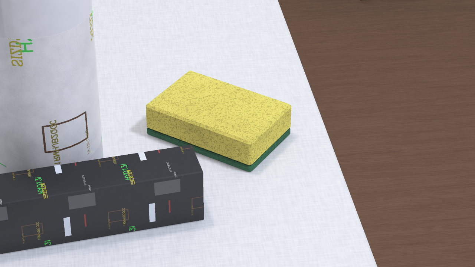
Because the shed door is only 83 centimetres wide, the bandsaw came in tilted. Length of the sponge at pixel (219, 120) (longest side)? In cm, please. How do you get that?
Distance from the camera ≈ 93.0 cm
Edges: (153, 99), (281, 142)
Span in the image = √((281 - 153)² + (142 - 99)²) = 135 px
Focal length ≈ 1110 px
True span = distance from the camera · span in the image / focal length = 93.0 · 135 / 1110 = 11.3 cm
